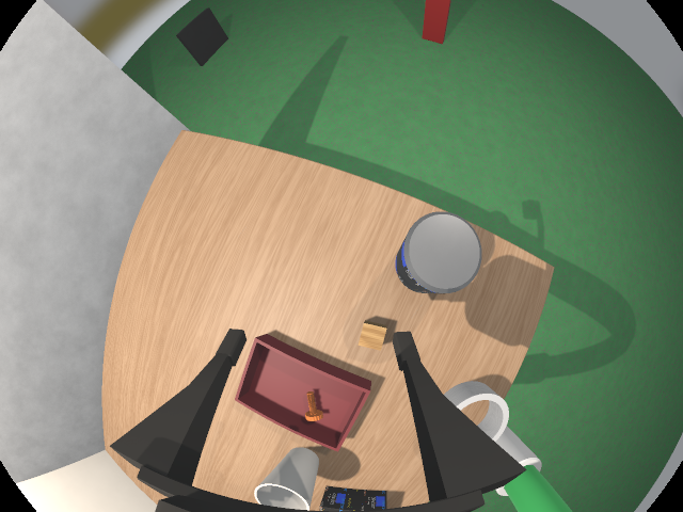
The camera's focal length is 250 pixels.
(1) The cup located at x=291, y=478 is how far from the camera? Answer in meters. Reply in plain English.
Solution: I'd say 0.21 meters.
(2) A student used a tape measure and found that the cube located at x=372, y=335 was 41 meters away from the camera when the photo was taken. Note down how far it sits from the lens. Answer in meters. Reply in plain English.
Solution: That 41 meters doesn't fit this picture. I'd estimate 0.279 meters.
